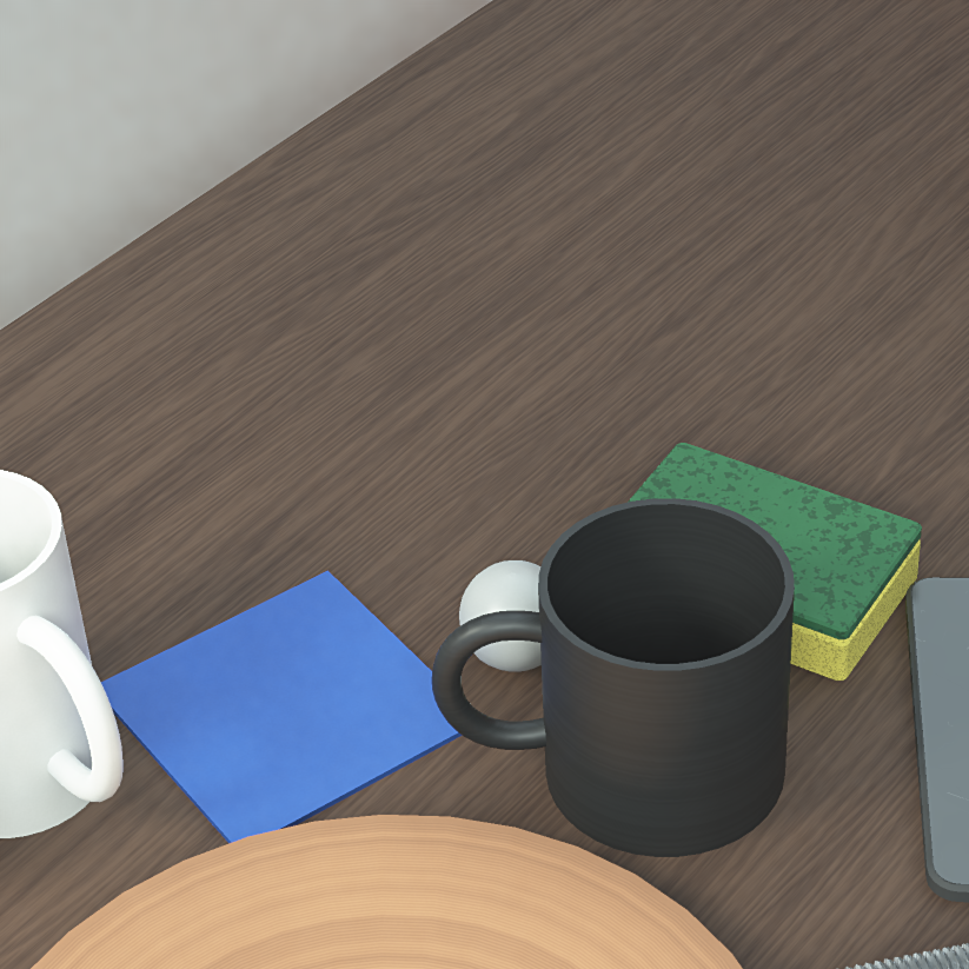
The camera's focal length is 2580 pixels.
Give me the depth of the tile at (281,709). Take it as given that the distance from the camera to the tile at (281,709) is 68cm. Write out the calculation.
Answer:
Depth = 68.0 cm (from the question)
Answer: 68.0 cm
